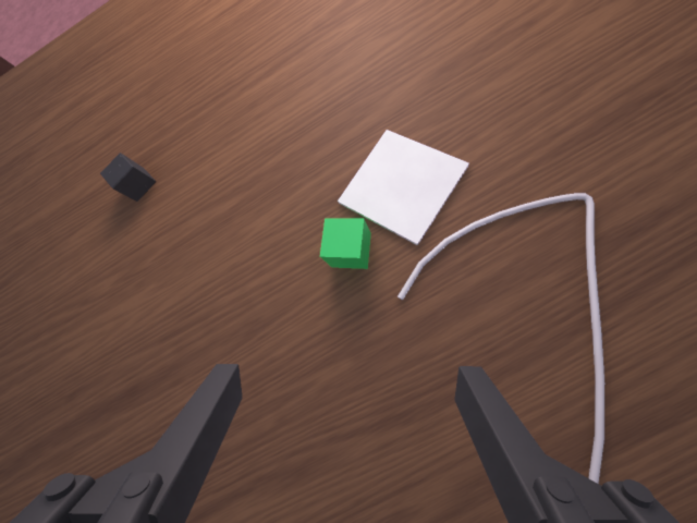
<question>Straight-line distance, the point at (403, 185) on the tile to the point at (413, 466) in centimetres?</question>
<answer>roughly 23.9 cm</answer>
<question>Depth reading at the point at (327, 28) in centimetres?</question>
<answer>Around 39.7 cm.</answer>
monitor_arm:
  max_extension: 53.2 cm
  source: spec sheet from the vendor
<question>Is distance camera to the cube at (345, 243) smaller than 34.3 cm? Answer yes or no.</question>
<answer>Yes.</answer>
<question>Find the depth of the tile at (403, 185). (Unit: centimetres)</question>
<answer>Somewhere near 30.6 cm.</answer>
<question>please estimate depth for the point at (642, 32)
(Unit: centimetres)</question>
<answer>Its depth is about 29.6 cm.</answer>
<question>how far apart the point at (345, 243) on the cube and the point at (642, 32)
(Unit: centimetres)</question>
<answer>Approximately 34.2 cm.</answer>
